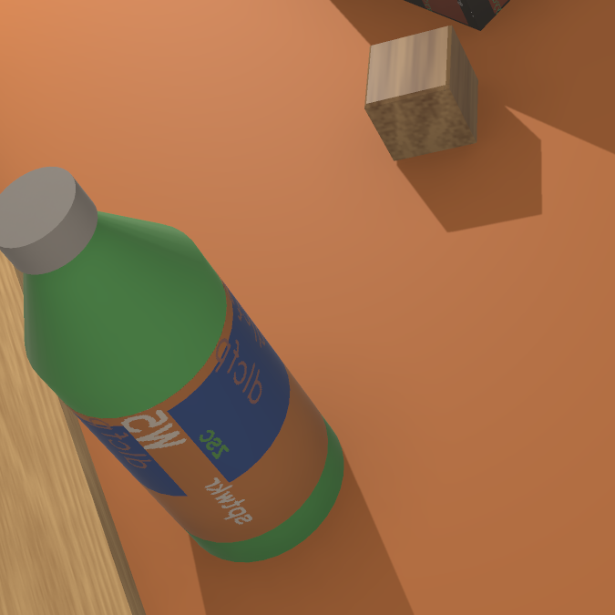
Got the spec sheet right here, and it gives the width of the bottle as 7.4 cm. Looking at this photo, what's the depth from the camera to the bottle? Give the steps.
Real span ~ 7.4 cm, as given
Edges: (80, 419), (237, 301)
Span in the image = sqrt((237 - 80)**2 + (419 - 301)**2) = 196 px
Focal length ~ 1530 px
Distance from the camera = focal length * real span / span in the image = 1530 * 7.4 / 196 = 57.8 cm
